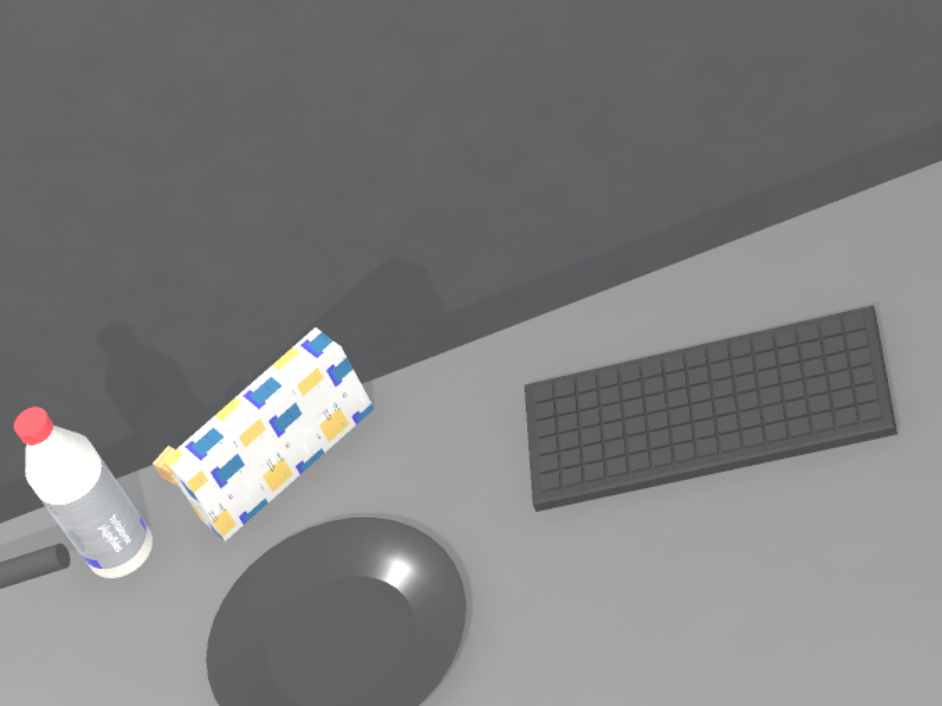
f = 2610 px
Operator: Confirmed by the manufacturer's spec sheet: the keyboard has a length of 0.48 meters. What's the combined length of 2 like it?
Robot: 0.96 meters
